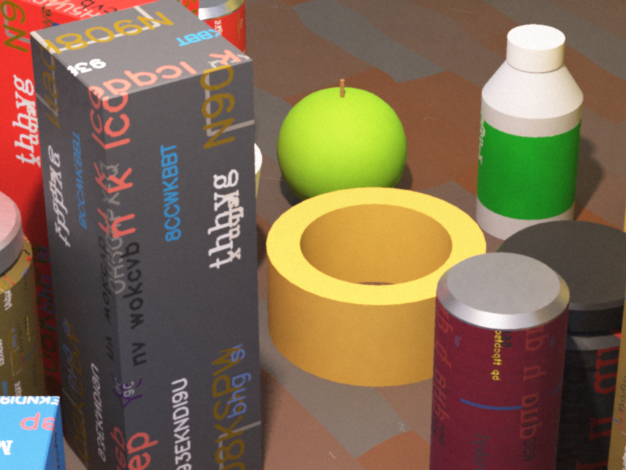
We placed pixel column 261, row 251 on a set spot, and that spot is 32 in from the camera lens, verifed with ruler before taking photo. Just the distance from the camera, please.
32 in
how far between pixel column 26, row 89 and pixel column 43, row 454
~5.5 in
